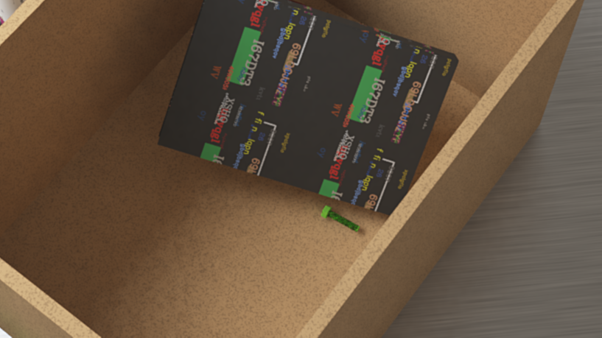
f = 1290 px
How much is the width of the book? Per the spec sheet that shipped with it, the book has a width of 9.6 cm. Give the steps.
Real size ≈ 9.6 cm, as given
No estimate is needed, so the answer is 9.6 cm.
